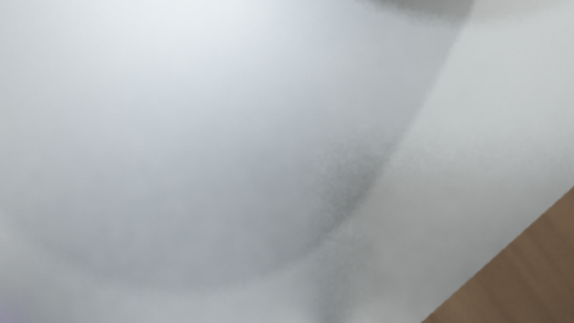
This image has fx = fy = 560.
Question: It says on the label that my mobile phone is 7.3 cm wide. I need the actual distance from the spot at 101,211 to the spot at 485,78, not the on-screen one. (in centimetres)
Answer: about 9.5 cm

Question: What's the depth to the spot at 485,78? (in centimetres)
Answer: about 12.6 cm

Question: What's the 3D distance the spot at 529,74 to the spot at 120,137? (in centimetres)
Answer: about 9.5 cm

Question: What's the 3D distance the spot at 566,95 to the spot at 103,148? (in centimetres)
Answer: about 10.8 cm

